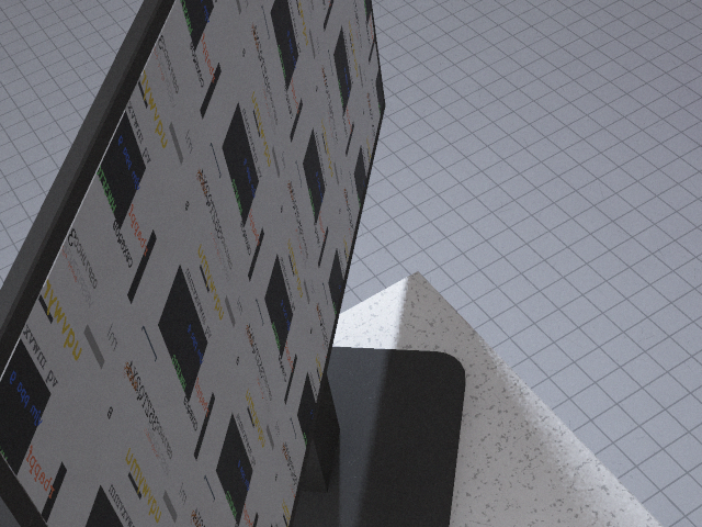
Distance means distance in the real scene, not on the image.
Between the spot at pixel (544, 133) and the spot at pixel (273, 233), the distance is 1.57 meters.
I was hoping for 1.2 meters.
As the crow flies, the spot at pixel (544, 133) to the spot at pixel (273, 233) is 1.57 meters.
